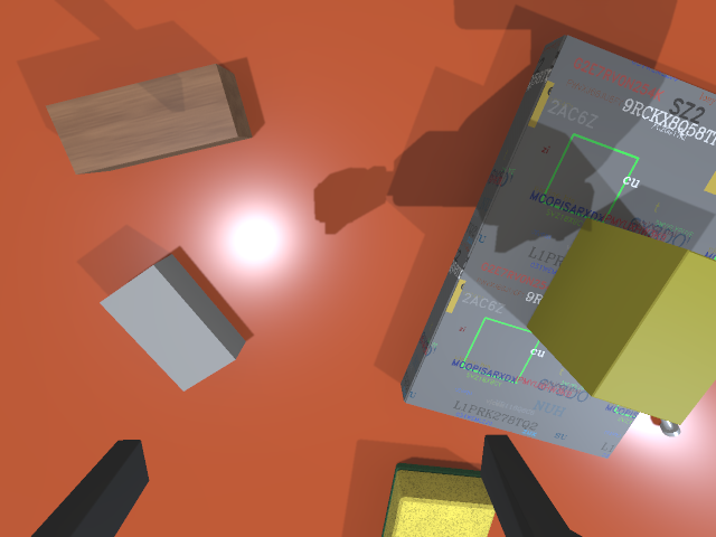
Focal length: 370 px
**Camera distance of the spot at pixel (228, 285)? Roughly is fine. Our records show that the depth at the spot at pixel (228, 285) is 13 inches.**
From what you told me, 13 inches.

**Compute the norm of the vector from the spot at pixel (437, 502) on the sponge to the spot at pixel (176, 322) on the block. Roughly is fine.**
Straight line: 12 inches.

